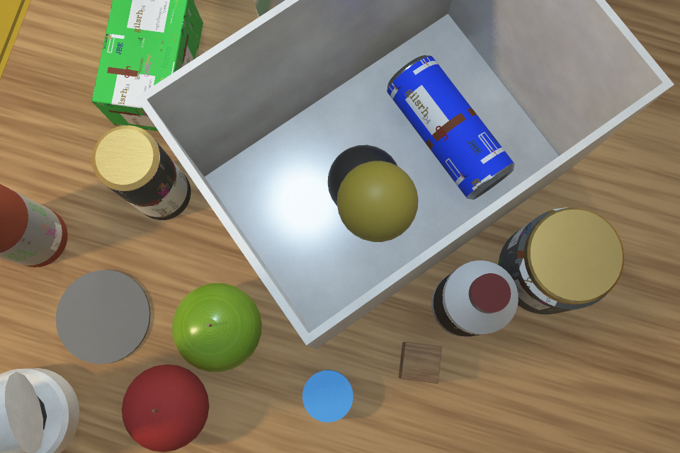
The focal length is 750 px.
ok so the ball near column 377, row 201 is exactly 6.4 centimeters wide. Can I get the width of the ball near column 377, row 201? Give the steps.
Actual span ≈ 6.4 cm, as given
There's nothing to calculate: the width is 6.4 cm.
